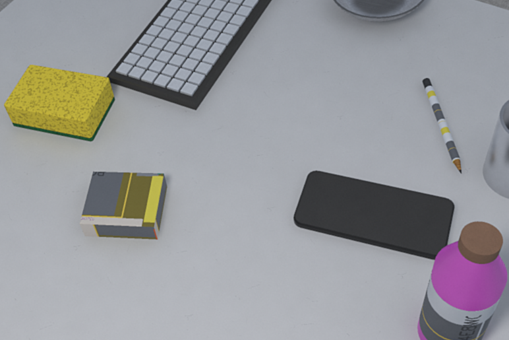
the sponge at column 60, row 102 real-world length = 4.8 inches
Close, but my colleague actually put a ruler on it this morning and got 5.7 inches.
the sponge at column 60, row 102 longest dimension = 5.7 inches
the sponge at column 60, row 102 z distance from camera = 41.2 inches
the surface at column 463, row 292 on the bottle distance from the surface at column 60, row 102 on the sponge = 23.7 inches
